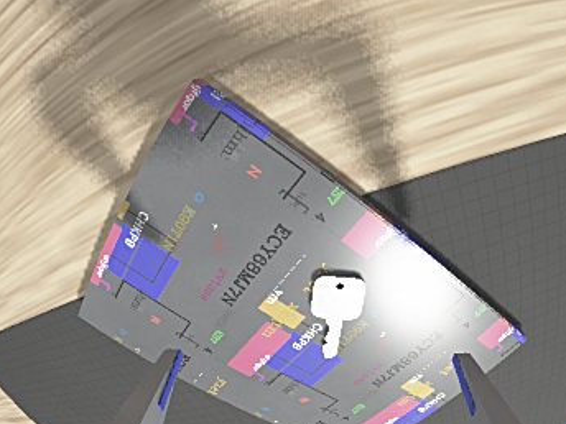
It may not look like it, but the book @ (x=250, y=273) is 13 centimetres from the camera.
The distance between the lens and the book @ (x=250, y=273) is 13 centimetres.
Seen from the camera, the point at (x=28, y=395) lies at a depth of 19.7 centimetres.
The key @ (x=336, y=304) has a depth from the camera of 12.9 centimetres.
